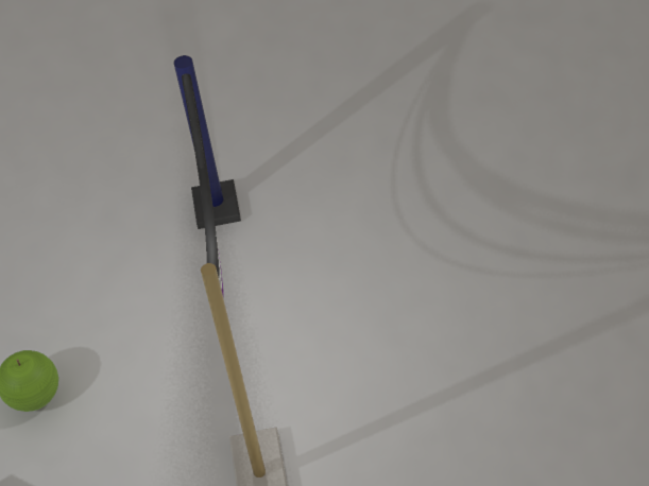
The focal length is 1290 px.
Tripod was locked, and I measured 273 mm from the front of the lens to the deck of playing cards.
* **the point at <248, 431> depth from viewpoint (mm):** 1382
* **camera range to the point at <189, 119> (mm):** 1536
